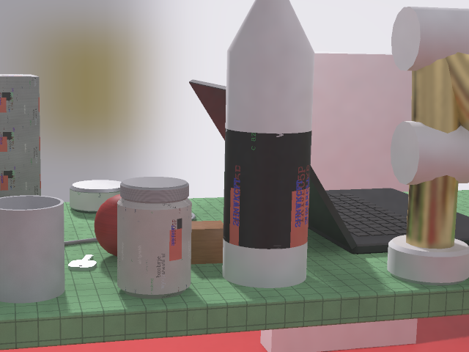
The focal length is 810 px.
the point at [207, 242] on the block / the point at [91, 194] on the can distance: 29.4cm
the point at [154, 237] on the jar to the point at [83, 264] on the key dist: 14.9cm
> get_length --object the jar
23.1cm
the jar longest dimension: 23.1cm
